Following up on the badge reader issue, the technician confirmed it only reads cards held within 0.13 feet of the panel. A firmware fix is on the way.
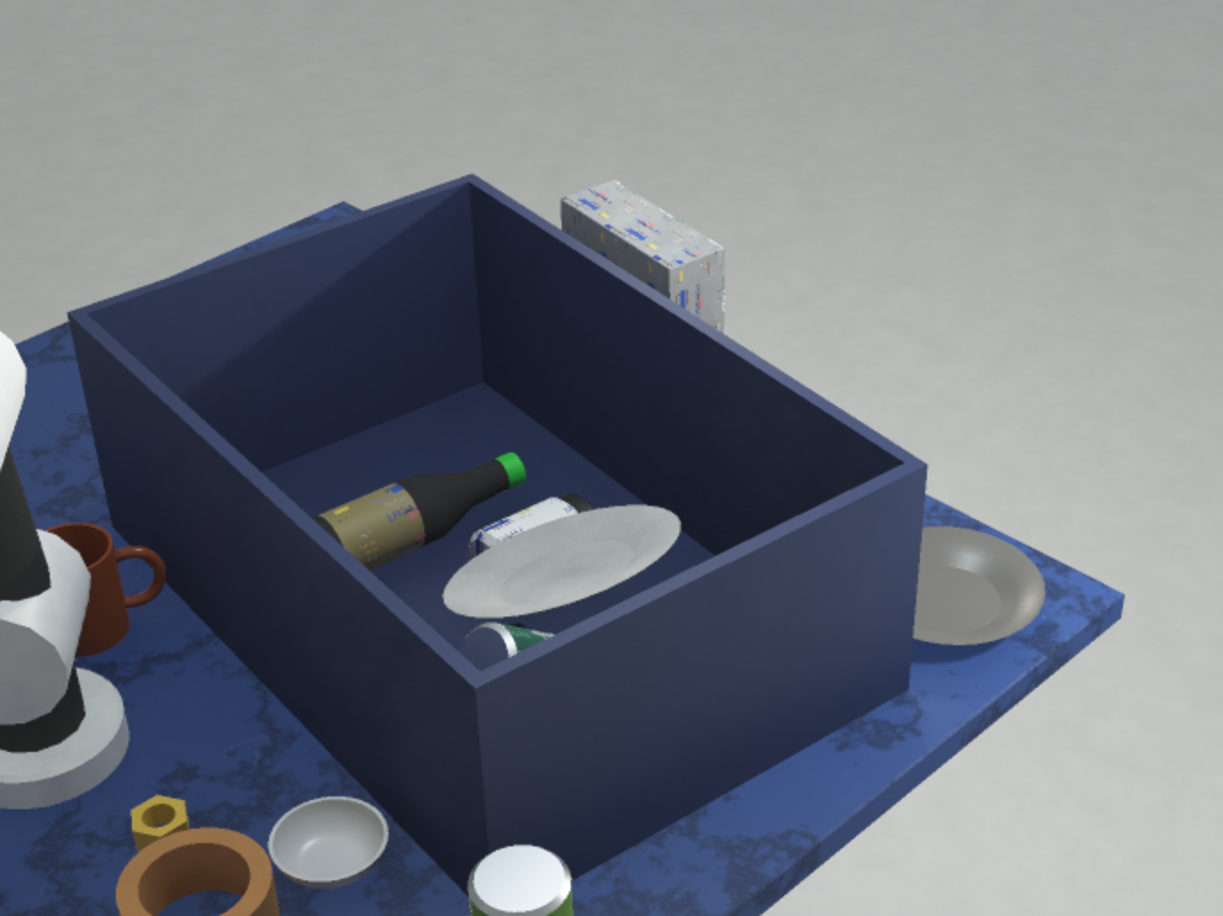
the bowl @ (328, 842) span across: 0.3 feet
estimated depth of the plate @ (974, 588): 5.7 feet
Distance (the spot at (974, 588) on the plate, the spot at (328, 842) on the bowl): 1.9 feet
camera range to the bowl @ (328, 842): 4.9 feet
